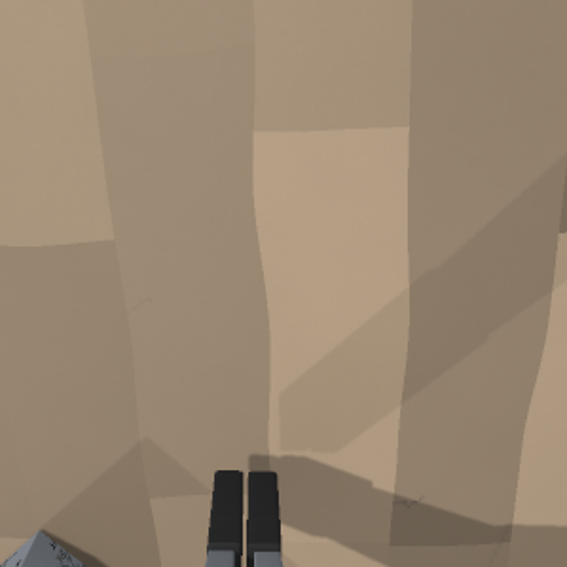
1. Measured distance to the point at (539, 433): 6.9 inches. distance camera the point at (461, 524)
7.2 inches.
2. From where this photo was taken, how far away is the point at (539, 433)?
6.9 inches.
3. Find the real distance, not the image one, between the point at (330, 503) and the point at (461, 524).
1.5 inches.
